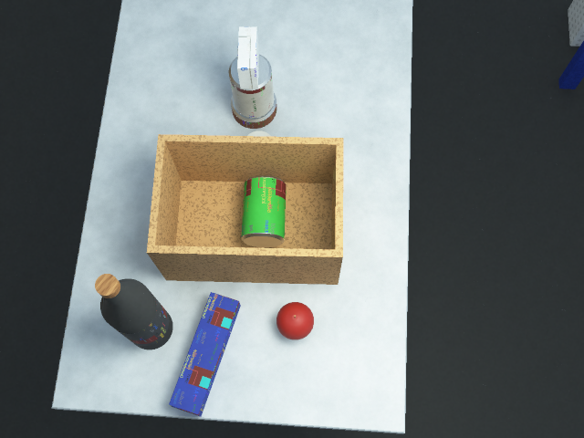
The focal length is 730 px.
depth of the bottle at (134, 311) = 1045 mm
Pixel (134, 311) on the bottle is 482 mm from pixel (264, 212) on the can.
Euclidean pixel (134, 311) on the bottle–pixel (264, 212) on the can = 482 mm
